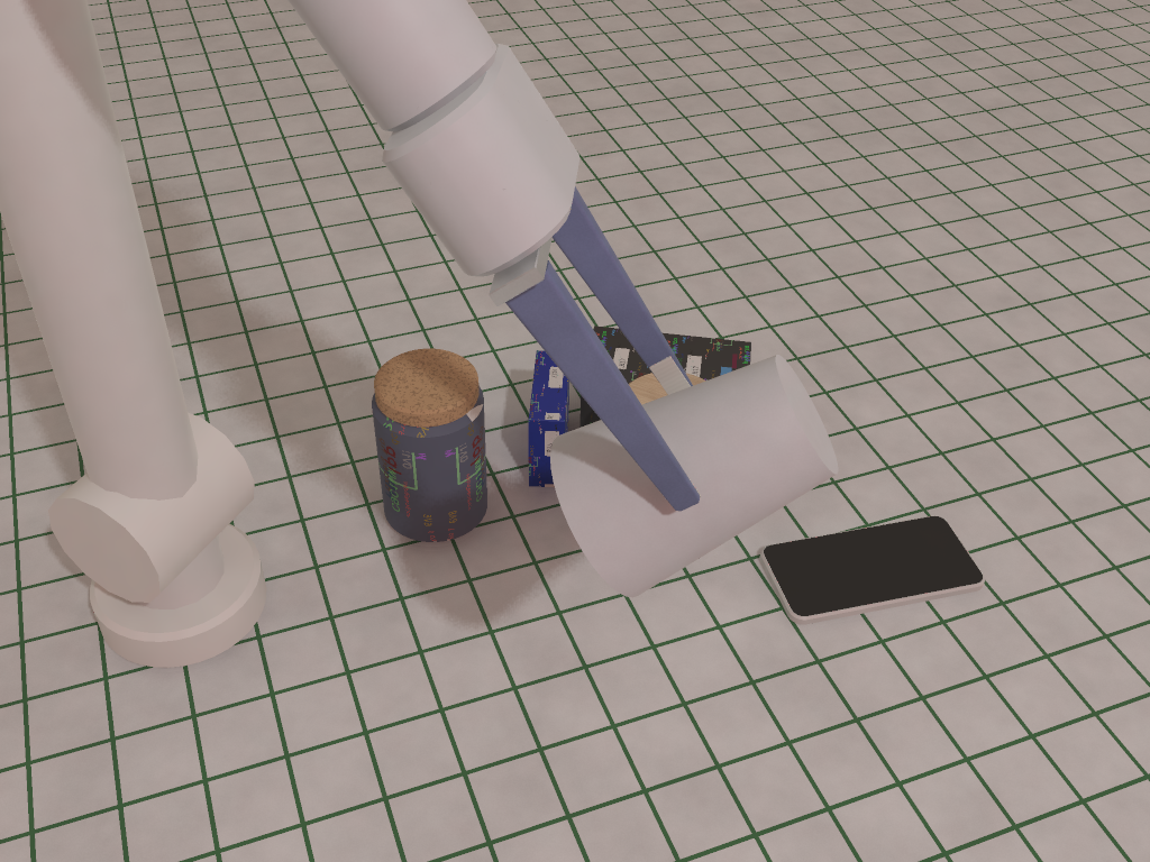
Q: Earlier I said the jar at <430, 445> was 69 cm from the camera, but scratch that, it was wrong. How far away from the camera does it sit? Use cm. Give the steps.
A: Physical size ≈ 7.6 cm
Edges: (376, 448), (485, 442)
Apparent size = √((485 − 376)² + (448 − 442)²) = 109 px
Focal length ≈ 1200 px
Distance = focal length × physical size ÷ apparent size = 1200 × 7.6 ÷ 109 = 83.7 cm
